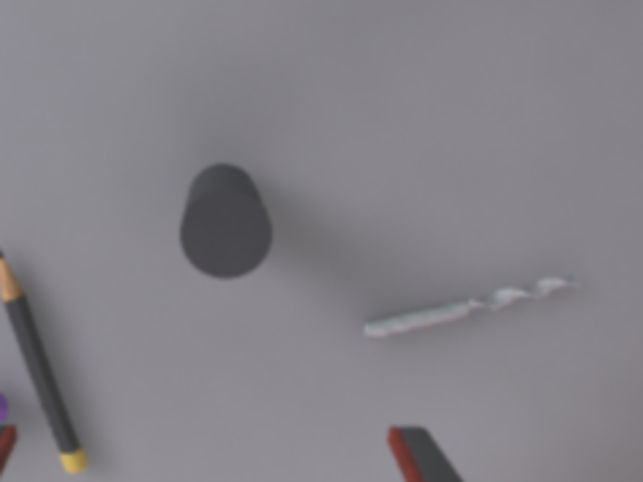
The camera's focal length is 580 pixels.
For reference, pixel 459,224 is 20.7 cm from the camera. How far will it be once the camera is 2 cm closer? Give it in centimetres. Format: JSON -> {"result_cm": 18.7}
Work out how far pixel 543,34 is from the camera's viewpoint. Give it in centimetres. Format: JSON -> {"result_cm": 19.5}
